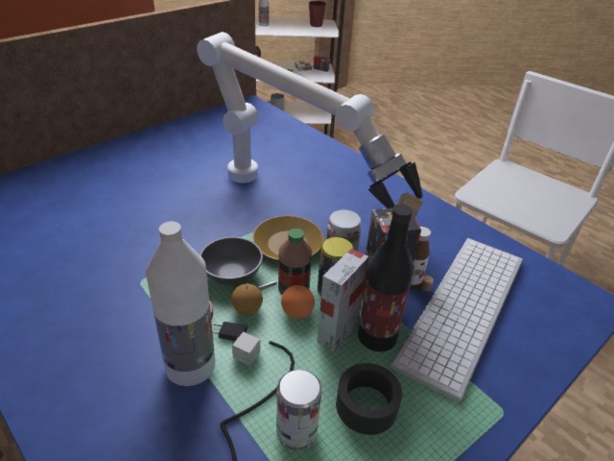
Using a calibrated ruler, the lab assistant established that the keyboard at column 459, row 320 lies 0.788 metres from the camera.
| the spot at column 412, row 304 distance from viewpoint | 0.829 metres |
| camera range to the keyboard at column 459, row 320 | 0.788 metres |
